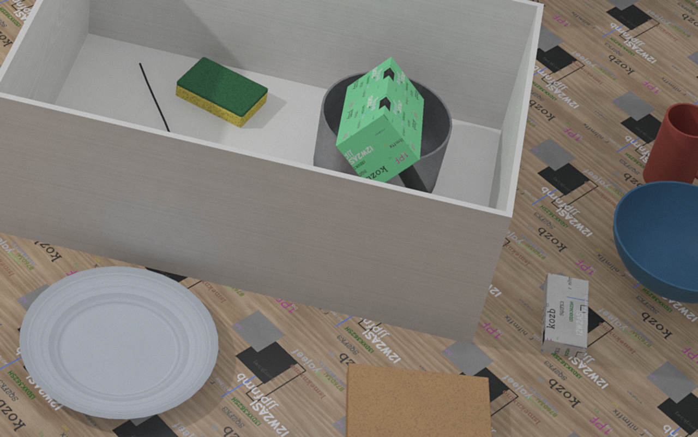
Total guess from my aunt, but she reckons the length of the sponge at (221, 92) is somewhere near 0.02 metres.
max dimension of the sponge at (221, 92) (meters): 0.11
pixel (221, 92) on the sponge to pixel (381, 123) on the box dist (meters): 0.34
